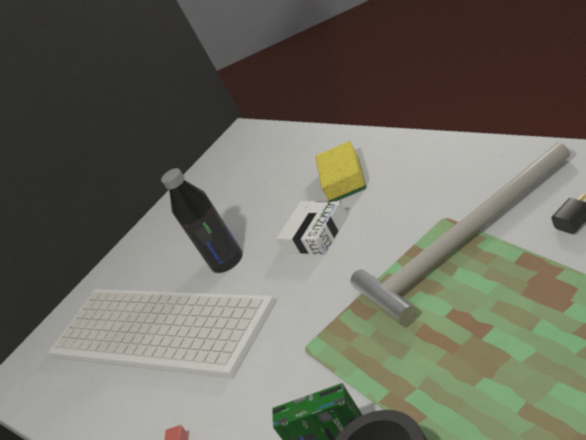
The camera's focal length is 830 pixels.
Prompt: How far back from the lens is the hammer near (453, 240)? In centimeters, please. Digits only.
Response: 104.6

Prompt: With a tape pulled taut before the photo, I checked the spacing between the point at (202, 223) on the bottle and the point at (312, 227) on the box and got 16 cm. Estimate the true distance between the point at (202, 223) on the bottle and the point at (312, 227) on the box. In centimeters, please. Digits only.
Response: 16

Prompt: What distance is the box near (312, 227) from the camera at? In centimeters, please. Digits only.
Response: 120

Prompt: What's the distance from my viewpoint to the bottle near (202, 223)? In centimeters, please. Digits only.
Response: 121.2

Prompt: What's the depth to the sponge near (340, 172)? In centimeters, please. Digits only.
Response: 126.7

